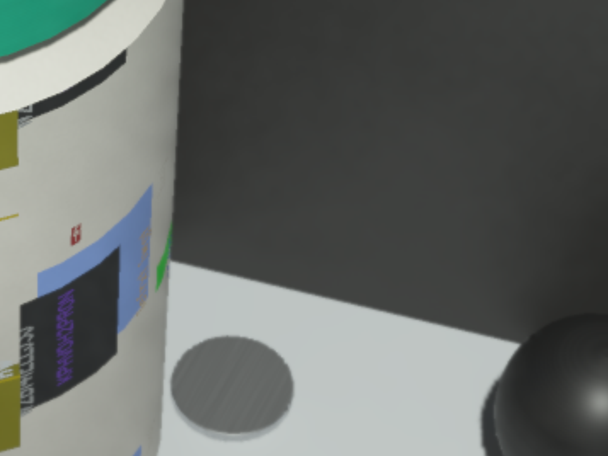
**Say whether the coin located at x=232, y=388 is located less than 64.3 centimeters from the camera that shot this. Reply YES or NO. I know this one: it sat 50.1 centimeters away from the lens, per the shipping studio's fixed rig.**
YES.

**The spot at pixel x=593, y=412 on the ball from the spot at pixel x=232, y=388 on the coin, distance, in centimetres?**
Around 6.2 centimeters.

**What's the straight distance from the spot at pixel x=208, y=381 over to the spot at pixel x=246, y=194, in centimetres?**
Around 3 centimeters.

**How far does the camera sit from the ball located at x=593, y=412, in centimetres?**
Around 47.1 centimeters.

